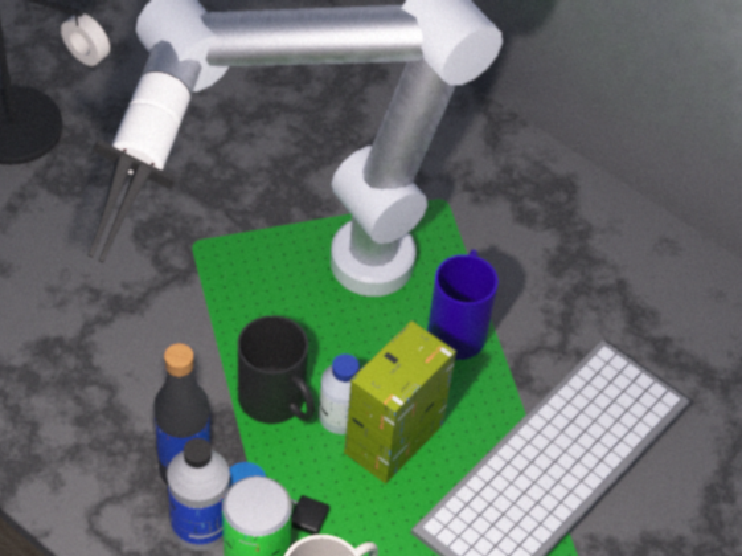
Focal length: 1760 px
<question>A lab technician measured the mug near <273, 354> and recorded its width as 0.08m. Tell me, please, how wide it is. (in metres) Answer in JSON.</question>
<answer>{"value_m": 0.08}</answer>
